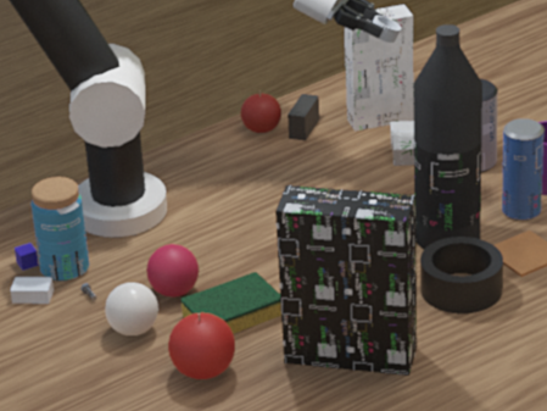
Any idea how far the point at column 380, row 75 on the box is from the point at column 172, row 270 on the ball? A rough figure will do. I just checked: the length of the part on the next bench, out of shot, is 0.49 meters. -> 0.5 meters
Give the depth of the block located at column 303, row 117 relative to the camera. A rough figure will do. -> 2.7 meters
